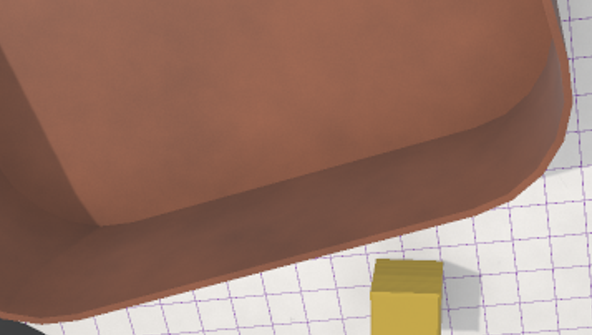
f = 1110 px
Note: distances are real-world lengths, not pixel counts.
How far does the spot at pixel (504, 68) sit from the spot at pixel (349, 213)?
9.6cm.
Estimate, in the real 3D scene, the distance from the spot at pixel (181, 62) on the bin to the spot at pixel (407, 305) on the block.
15cm.
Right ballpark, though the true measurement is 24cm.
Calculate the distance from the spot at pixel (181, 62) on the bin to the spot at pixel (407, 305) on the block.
24cm.
